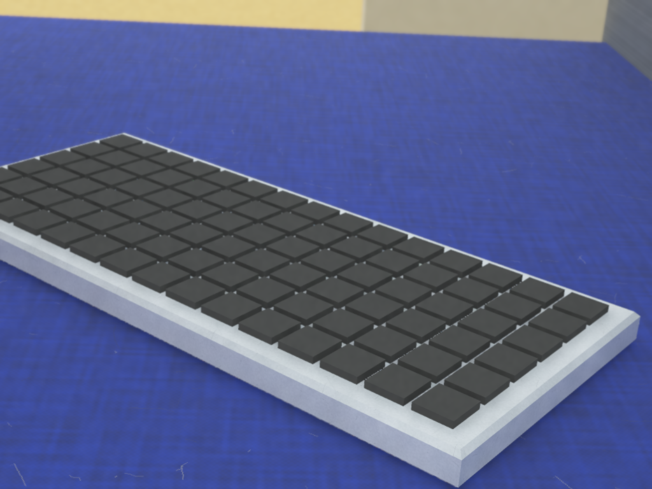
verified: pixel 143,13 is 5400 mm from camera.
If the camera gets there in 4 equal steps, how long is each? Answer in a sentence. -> It works out to 1350 mm.
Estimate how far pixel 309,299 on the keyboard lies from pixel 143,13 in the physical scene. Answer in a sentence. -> From pixel 309,299 on the keyboard to pixel 143,13 it is 5117 mm.
